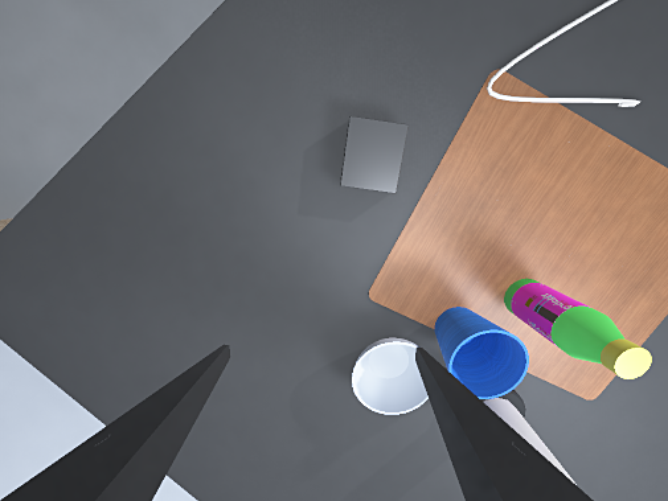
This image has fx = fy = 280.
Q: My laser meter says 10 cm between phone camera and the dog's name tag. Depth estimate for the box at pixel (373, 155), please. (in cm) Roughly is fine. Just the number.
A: 30
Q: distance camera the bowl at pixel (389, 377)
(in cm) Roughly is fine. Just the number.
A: 39
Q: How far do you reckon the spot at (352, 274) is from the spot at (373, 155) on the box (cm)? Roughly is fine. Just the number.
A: 15
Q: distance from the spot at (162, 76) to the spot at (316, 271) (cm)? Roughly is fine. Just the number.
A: 28
